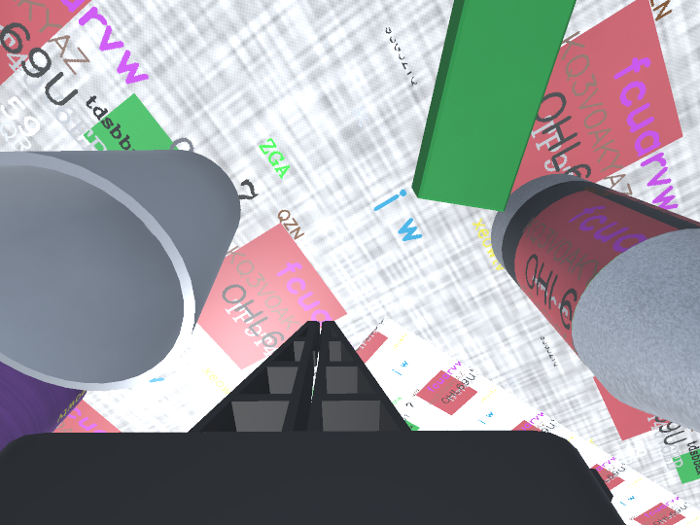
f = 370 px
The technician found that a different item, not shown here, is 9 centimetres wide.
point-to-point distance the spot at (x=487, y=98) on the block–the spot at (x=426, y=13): 4 centimetres
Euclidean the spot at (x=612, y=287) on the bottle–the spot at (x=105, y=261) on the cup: 17 centimetres
